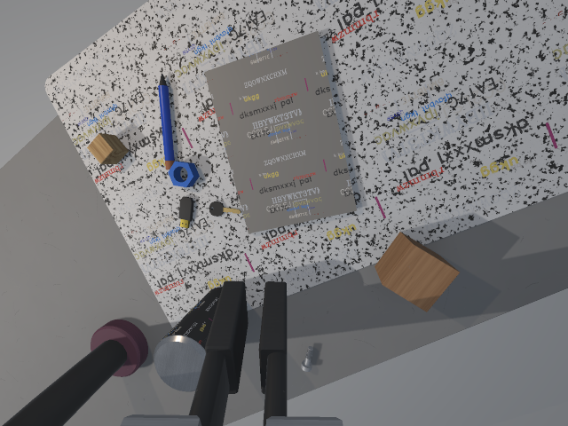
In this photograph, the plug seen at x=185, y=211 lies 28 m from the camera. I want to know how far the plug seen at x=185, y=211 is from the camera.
It looks closer to 0.372 m, so I'd double-check that 28 m.
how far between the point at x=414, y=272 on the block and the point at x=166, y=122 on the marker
Just about 0.35 m.
